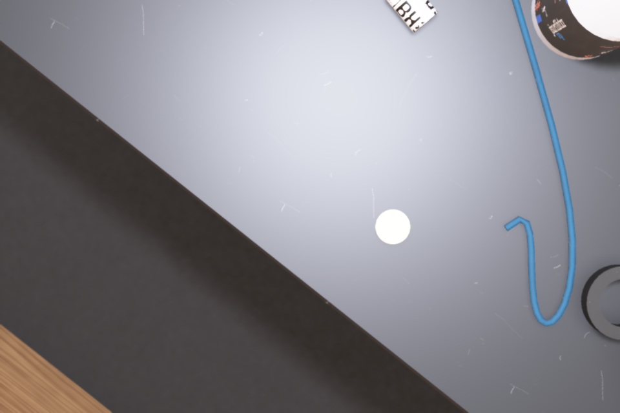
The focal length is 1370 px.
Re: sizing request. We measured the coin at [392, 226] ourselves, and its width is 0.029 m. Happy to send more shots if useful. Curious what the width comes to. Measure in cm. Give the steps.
Physical span = 2.9 cm (given)
There's nothing to calculate: the width is 2.9 cm.
